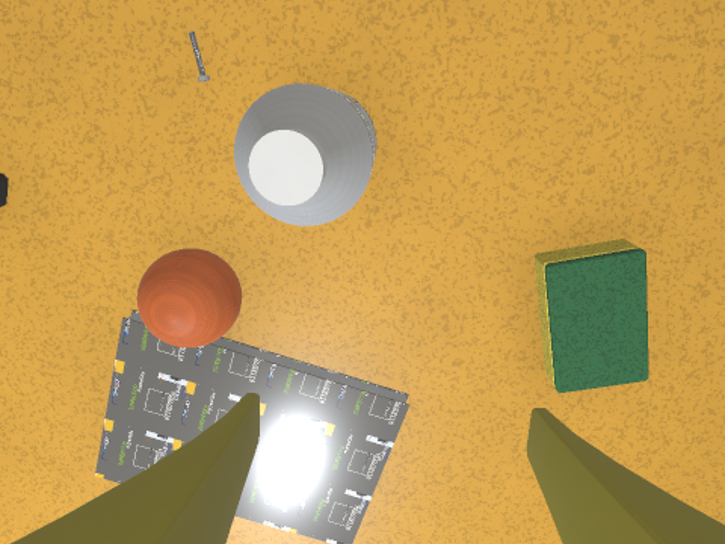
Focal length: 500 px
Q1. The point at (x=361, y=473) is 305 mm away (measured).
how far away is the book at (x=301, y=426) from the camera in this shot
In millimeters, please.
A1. Approx. 296 mm

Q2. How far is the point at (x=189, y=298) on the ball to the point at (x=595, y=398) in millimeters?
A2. Approx. 236 mm

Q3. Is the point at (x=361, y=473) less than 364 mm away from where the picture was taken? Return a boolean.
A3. True

